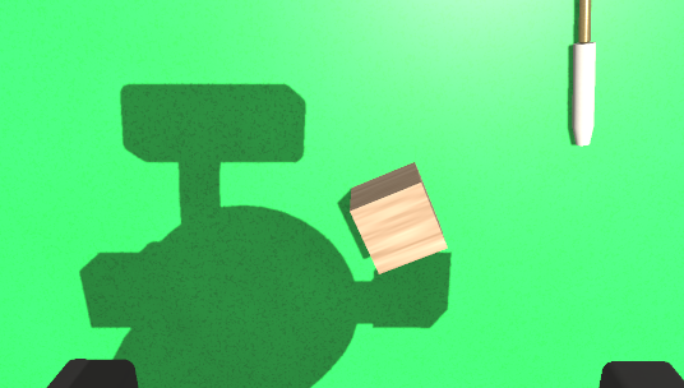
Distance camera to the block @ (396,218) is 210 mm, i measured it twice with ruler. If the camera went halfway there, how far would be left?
105 mm
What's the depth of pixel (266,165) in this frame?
235 mm
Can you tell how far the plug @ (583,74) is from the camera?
211 mm
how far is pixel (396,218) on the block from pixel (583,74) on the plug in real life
87 mm
